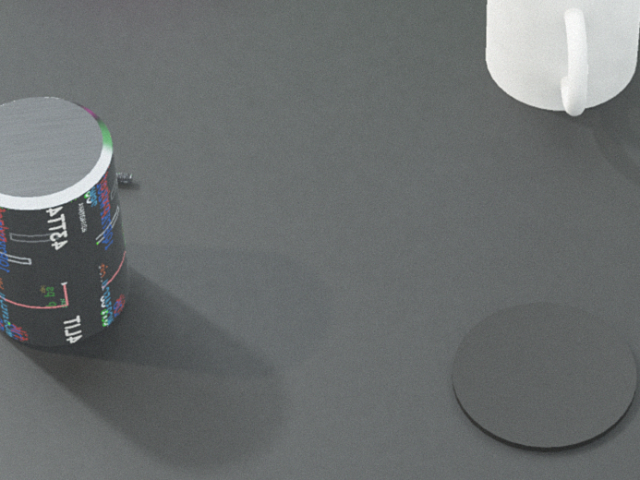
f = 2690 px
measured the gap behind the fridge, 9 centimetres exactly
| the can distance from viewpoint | 127 centimetres |
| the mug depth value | 140 centimetres |
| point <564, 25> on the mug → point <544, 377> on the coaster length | 20 centimetres |
